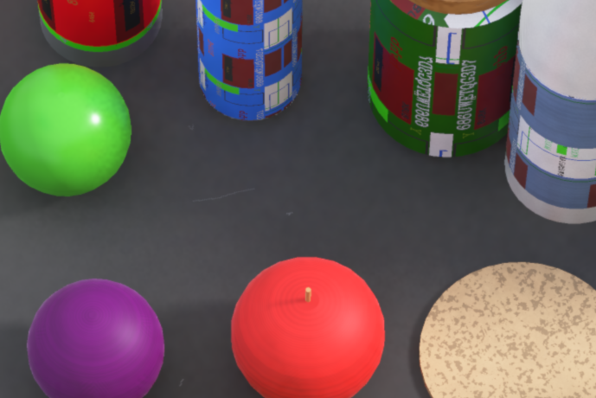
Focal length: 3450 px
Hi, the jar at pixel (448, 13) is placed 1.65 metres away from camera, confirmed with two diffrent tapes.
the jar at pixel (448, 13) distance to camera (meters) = 1.65
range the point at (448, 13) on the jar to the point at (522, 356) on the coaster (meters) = 0.18
